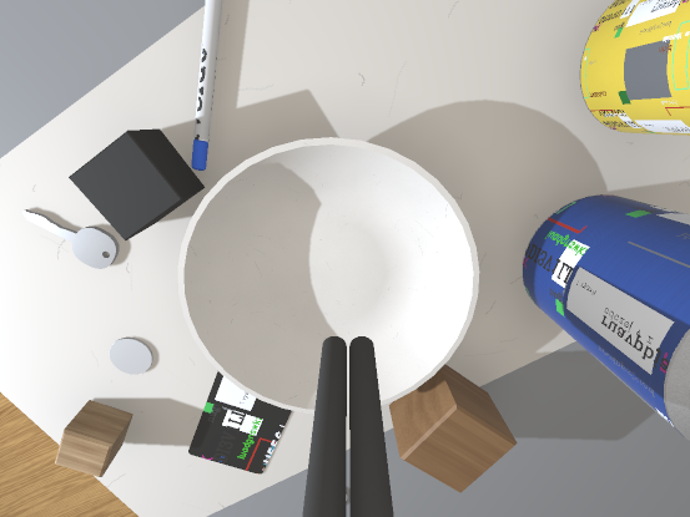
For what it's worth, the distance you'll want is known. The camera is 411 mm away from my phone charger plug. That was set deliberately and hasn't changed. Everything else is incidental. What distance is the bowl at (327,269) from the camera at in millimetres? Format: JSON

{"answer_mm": 220}

